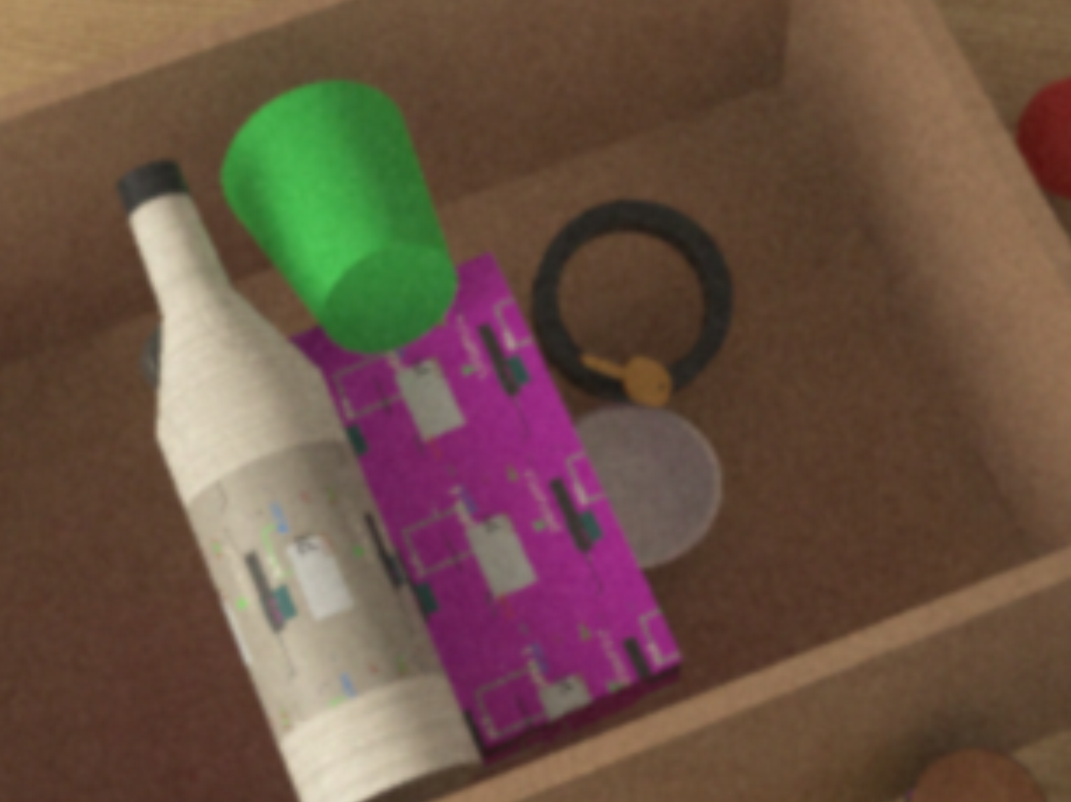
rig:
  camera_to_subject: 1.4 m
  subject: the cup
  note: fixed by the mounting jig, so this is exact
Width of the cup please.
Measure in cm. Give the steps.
Distance from the camera = 140.0 cm (your figure)
Endpoints: (263, 249), (425, 191)
Size in the image = √((425 - 263)² + (249 - 191)²) = 172 px
Focal length ≈ 3060 px
True size = distance from the camera × size in the image / focal length = 140.0 × 172 / 3060 = 7.9 cm
